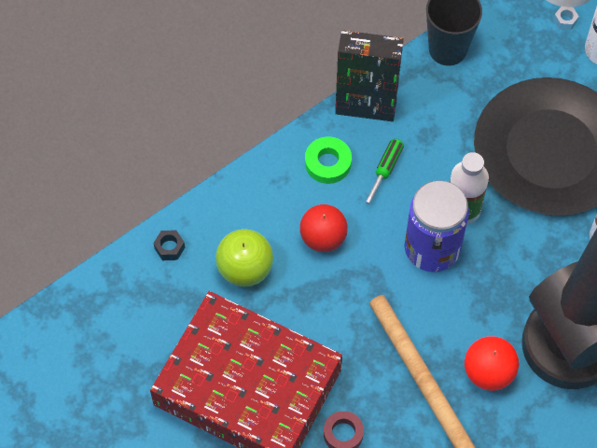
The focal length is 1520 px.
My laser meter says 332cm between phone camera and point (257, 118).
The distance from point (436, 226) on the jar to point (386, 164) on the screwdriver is 21cm.
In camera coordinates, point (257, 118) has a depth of 332cm.
